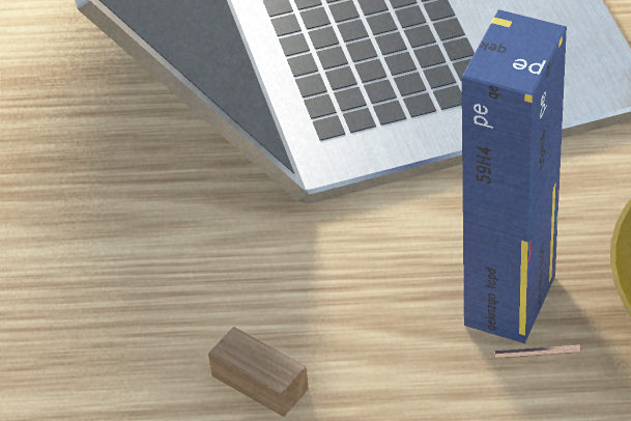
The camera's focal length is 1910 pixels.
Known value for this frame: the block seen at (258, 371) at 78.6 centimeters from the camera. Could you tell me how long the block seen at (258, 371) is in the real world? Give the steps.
Distance = 78.6 cm, as given
Opposite edges: (214, 346), (302, 395)
Span in pixels = √((302 − 214)² + (395 − 346)²) = 101 px
Actual span = distance × span in pixels ÷ focal length = 78.6 × 101 ÷ 1910 = 4.2 cm
